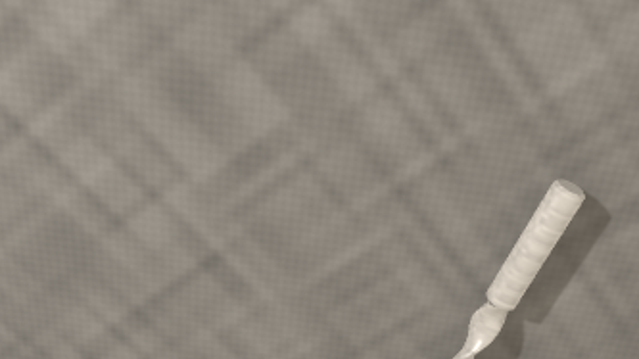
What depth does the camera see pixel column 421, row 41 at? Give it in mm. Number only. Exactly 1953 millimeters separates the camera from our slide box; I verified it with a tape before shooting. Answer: 150
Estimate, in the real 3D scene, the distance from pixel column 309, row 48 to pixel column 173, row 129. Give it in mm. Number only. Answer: 34
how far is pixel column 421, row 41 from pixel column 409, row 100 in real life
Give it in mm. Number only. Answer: 12
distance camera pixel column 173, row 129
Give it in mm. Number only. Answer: 162
